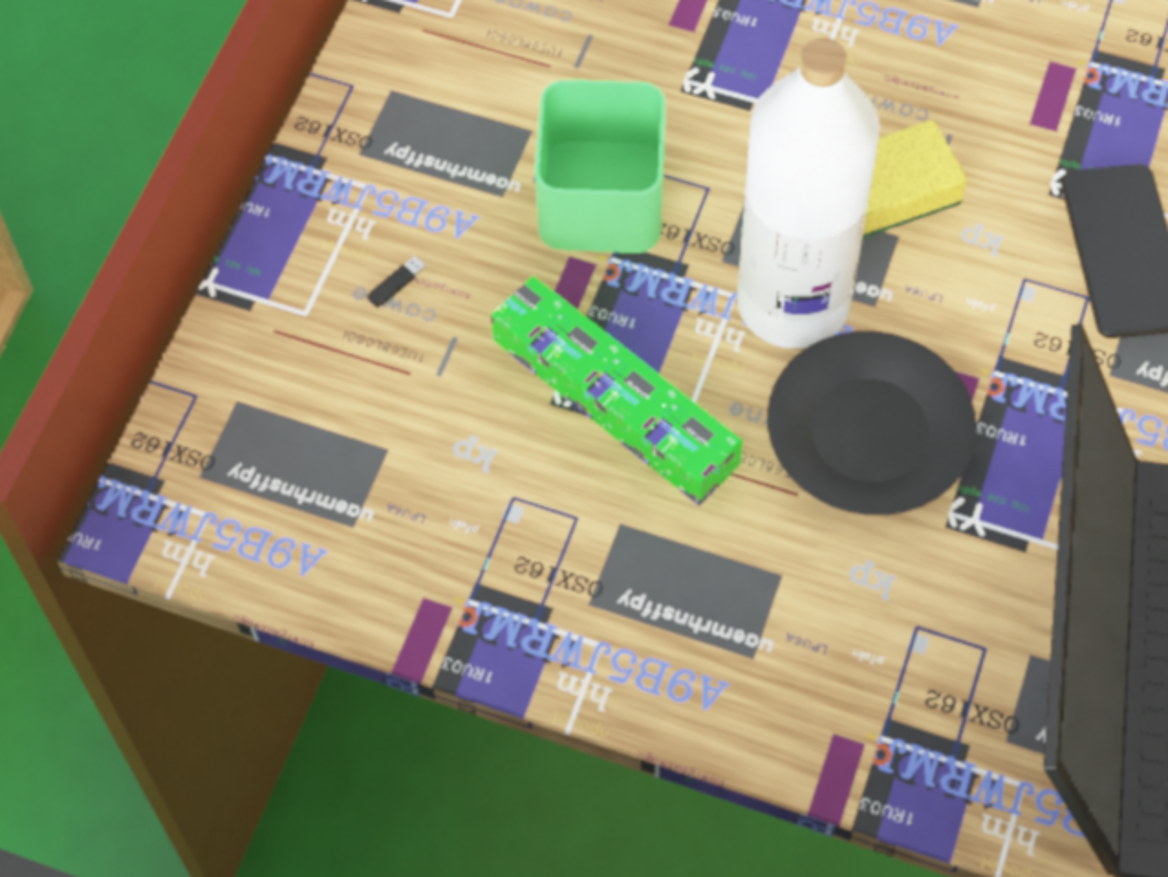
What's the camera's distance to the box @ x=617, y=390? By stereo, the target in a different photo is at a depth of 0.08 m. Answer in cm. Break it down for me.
Physical size ≈ 5.7 cm
Opposite edges: (591, 419), (639, 359)
Apparent size = sqrt((639 - 591)^2 + (419 - 359)^2) = 77 px
Focal length ≈ 2290 px
Distance = focal length * physical size / apparent size = 2290 * 5.7 / 77 = 169.5 cm
